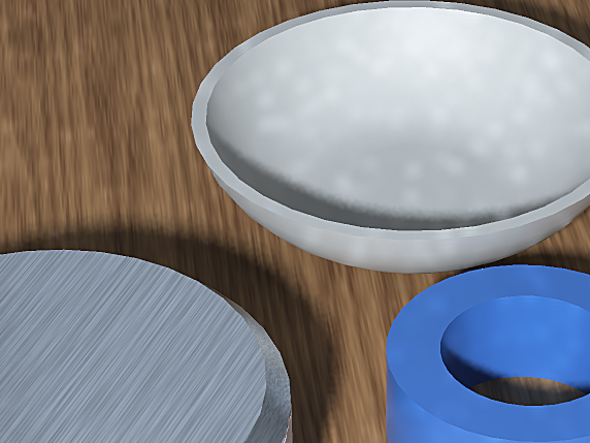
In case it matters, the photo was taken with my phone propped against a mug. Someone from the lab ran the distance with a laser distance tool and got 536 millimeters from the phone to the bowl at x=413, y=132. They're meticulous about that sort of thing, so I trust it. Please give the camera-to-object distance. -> 536 millimeters.
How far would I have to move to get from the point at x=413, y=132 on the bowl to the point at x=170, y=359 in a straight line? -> 129 millimeters.
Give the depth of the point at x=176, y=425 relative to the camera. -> 409 millimeters.
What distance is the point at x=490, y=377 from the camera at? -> 472 millimeters.
